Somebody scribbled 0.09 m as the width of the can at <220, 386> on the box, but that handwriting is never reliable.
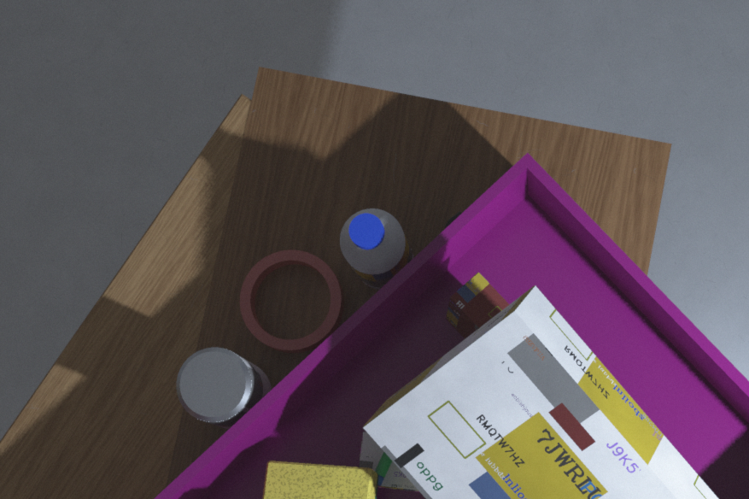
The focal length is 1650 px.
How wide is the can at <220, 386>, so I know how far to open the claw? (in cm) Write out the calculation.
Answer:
Distance from the camera ≈ 145.0 cm
Edge pixels: (188, 412), (245, 359)
Apparent size = √((245 - 188)² + (412 - 359)²) = 78 px
Actual size = distance from the camera · apparent size / focal length = 145.0 · 78 / 1650 = 6.9 cm
